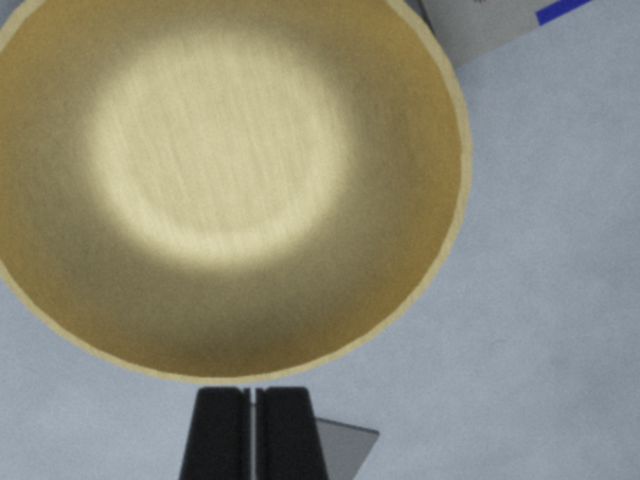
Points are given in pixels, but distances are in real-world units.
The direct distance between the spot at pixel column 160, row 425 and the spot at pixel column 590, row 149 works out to 0.2m.
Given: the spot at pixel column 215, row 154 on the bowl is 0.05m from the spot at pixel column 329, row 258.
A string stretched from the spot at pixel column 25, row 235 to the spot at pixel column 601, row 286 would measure 0.2m.
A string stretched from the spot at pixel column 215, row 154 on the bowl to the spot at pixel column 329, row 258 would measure 0.05m.
